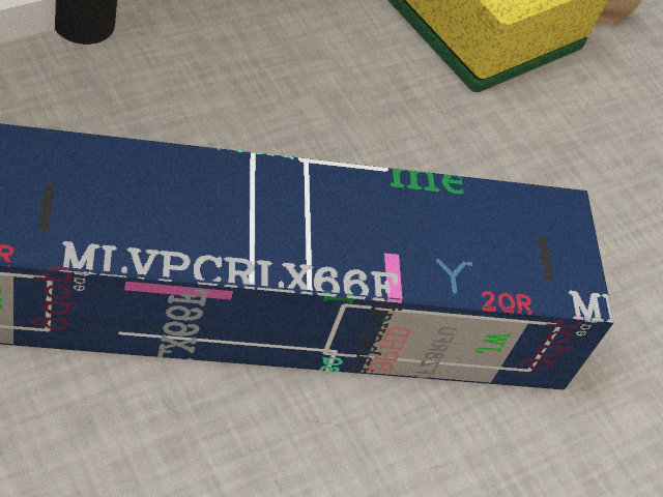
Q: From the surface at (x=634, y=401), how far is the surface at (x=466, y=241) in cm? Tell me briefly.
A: Estimated: 7.7 cm.
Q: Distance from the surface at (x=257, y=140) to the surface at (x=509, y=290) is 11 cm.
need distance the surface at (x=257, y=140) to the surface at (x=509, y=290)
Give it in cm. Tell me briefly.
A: Based on your figure, 11 cm.
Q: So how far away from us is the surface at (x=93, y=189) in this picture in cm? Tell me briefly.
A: The camera is 32.2 cm from the surface at (x=93, y=189).
